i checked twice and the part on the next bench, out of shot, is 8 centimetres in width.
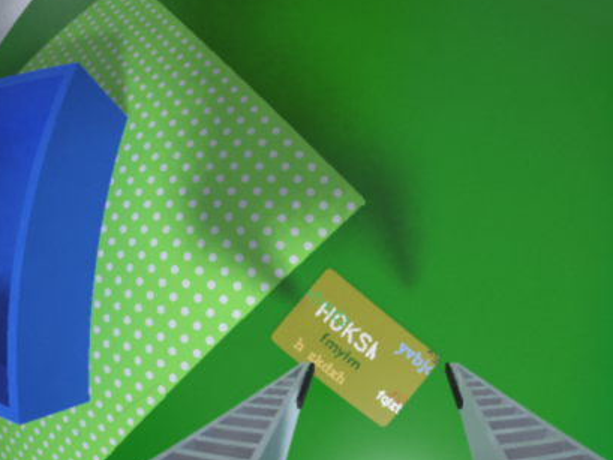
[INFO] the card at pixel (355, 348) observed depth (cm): 21
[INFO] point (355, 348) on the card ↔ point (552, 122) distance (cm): 22
